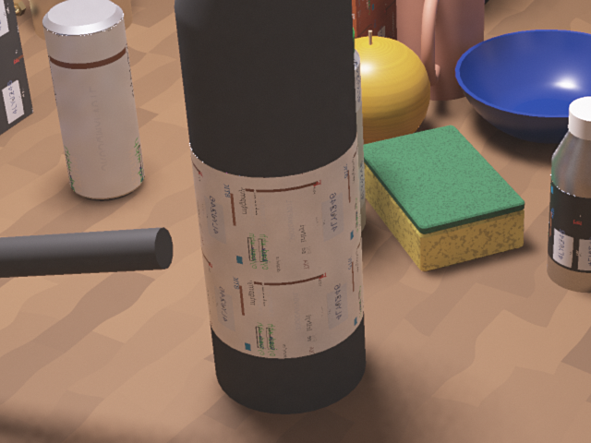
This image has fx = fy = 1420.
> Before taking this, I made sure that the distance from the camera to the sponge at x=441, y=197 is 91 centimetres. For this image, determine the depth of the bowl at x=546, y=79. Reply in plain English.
The bowl at x=546, y=79 sits 108.7 centimetres from the camera.
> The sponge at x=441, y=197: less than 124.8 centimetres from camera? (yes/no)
yes
